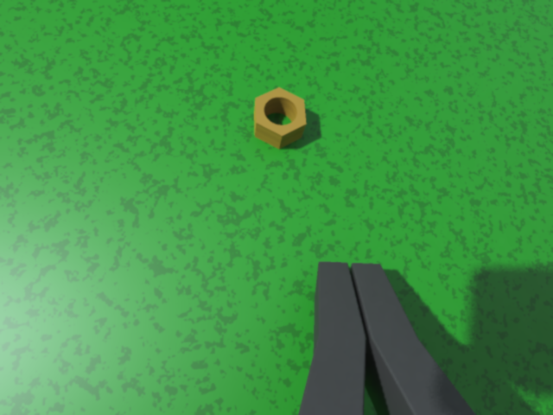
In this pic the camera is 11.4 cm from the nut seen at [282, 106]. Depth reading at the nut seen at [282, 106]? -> 11.4 cm.
